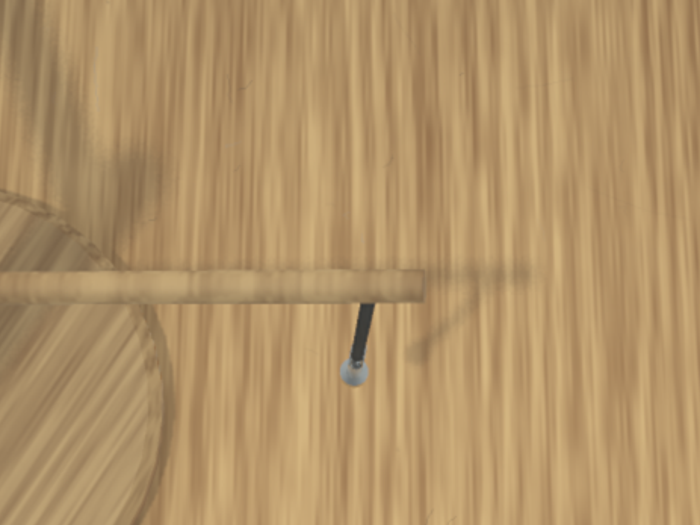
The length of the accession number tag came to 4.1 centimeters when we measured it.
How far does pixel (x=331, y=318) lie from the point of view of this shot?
39.5 centimeters
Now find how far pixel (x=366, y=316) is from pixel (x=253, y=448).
14 centimeters
